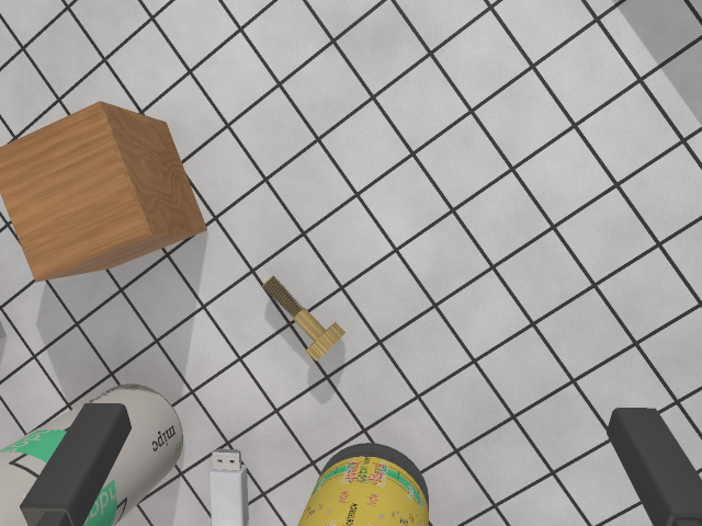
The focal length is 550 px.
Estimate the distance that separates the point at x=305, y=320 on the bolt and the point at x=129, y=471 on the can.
3.8in
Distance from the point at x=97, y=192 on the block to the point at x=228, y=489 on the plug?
6.1in
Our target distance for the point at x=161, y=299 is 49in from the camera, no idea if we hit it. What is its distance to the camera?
10.9in
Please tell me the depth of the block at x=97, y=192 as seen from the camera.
8.5in
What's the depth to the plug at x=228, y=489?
10.6in
